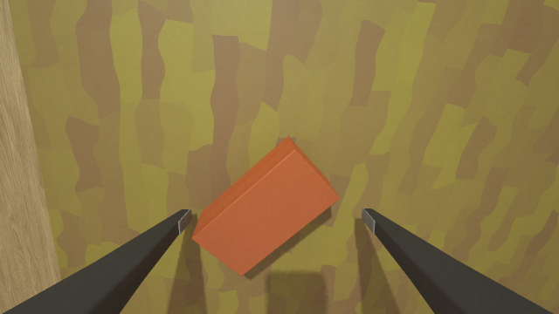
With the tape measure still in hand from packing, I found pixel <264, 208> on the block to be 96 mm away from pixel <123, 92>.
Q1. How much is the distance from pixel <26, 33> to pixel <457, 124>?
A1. 238 mm.

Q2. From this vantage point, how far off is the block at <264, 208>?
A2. 124 mm.

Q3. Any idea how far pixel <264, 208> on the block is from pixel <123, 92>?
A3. 96 mm.

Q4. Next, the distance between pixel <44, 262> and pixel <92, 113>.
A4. 1379 mm.

